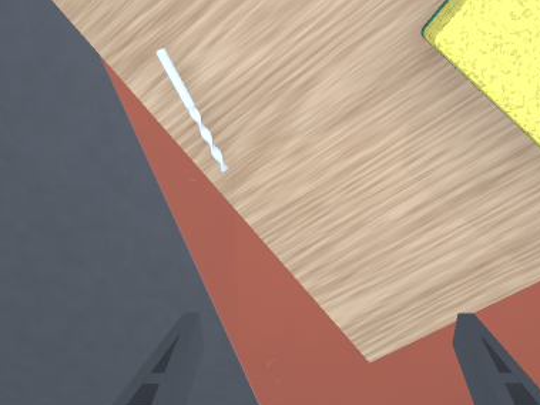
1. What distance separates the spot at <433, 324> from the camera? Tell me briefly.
Roughly 256 mm.
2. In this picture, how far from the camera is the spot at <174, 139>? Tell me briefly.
226 mm or so.
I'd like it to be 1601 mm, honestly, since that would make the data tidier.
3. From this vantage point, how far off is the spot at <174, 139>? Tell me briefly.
That's 226 mm.
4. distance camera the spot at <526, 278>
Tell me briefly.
Roughly 236 mm.
